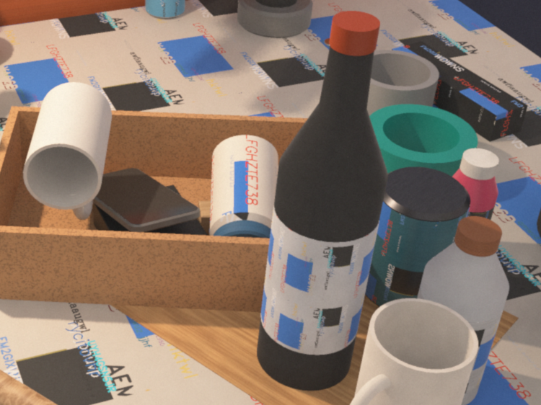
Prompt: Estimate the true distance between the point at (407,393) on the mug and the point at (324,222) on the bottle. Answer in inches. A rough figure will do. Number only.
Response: 5

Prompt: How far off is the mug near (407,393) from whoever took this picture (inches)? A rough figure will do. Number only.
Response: 25

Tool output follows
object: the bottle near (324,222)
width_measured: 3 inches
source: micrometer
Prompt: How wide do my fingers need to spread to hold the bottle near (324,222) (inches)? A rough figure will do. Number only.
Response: 3

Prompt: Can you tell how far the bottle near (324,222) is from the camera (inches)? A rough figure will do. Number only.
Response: 27

